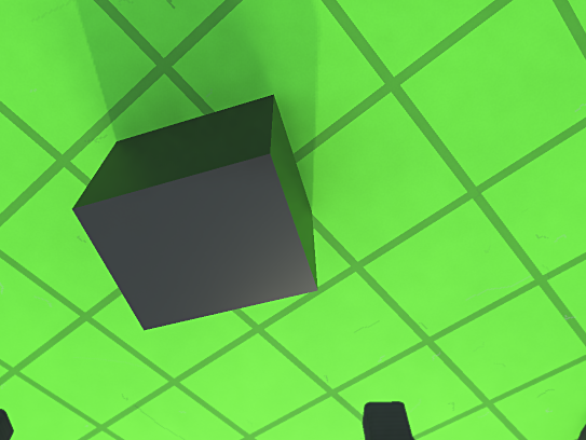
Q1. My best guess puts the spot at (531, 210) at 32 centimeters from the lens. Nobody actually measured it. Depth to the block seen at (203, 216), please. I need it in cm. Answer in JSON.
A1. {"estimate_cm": 16.1}

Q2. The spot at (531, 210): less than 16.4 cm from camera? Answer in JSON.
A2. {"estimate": false}

